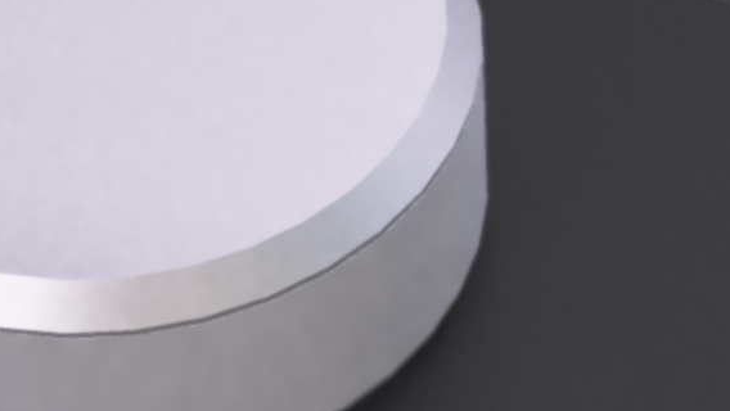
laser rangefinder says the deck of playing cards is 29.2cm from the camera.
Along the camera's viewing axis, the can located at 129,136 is 27.9cm out.
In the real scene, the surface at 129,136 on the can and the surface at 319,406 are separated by 3.8cm, point to point.
